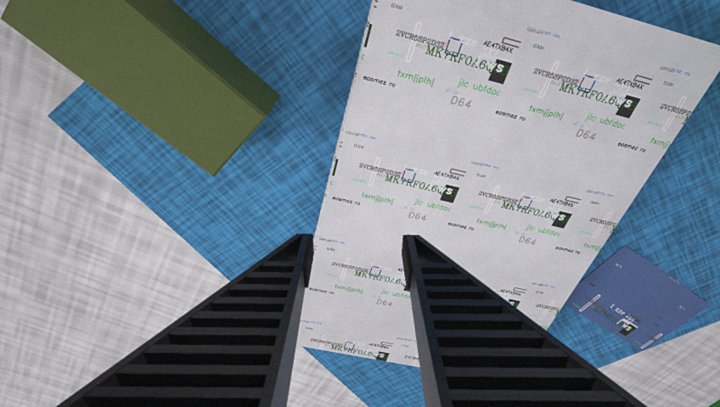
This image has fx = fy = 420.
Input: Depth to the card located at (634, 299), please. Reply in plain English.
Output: The card located at (634, 299) sits about 273 mm away.
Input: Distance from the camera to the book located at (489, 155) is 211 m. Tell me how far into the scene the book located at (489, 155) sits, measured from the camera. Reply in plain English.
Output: About 211 mm, going by the photo. Is 211 m a typo?
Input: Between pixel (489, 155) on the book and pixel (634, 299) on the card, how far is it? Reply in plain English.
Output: Roughly 156 mm in a straight line.
